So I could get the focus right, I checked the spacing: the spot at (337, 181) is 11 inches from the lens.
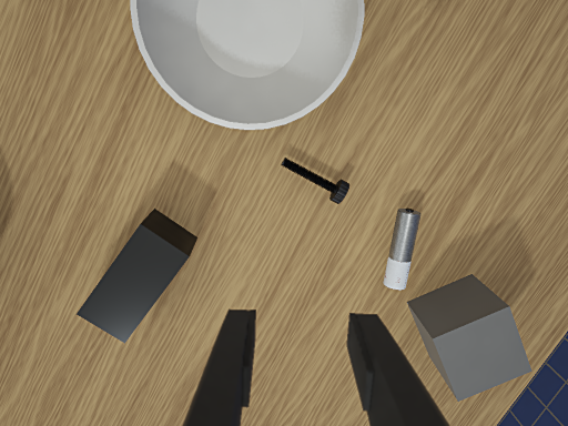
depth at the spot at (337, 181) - 11 inches
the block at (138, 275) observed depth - 9.9 inches
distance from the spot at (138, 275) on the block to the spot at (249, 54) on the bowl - 5.5 inches
